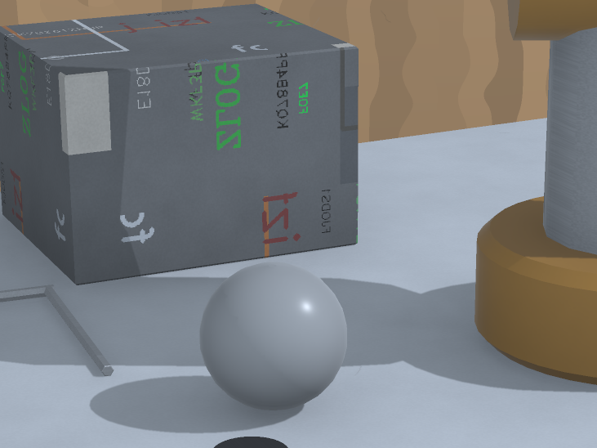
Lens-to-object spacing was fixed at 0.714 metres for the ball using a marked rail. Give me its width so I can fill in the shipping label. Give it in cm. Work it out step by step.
Distance from the camera = 71.4 cm, as given
Opposite edges: (199, 336), (346, 336)
Span in pixels = 346 - 199 = 147 px
Focal length ≈ 1860 px
Real span = distance from the camera · span in pixels / focal length = 71.4 · 147 / 1860 = 5.6 cm
